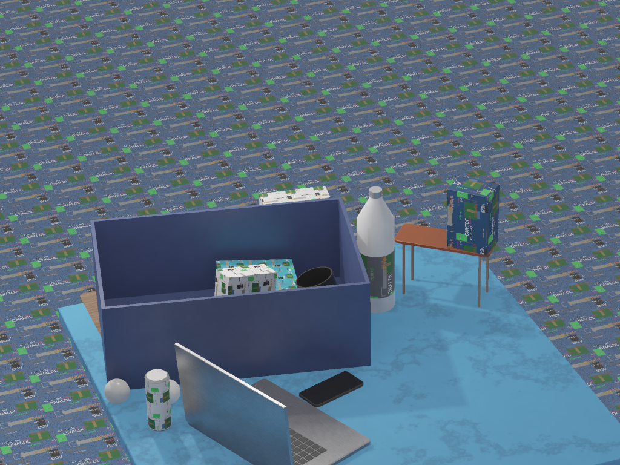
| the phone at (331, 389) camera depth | 4.9 metres |
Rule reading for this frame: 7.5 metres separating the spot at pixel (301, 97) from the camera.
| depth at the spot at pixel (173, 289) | 5 metres |
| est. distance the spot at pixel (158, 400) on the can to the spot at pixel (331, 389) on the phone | 0.4 metres |
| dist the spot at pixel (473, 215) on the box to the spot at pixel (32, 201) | 2.4 metres |
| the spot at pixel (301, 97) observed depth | 7.5 metres |
